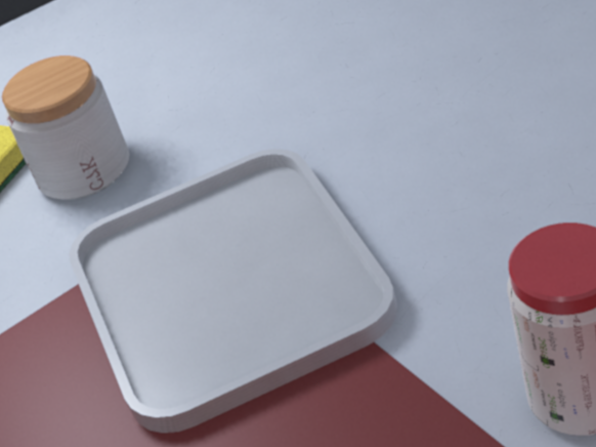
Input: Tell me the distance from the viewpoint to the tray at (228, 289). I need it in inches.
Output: 38.9 inches
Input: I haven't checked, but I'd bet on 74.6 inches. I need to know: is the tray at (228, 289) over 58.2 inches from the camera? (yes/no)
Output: no
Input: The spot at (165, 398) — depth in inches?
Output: 36.2 inches
